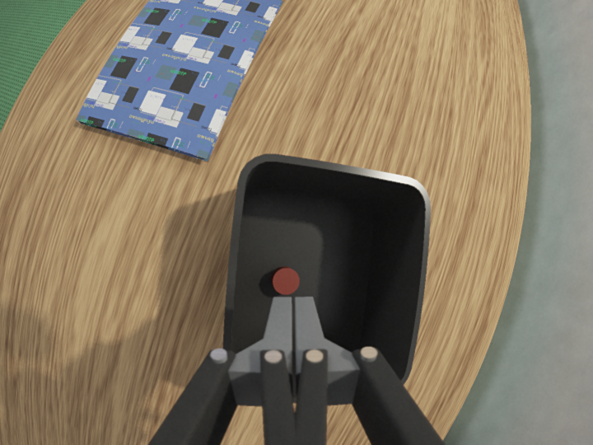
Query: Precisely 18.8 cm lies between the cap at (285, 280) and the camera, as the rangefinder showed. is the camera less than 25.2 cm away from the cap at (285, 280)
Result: Yes
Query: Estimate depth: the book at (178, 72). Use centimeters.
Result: 18.7
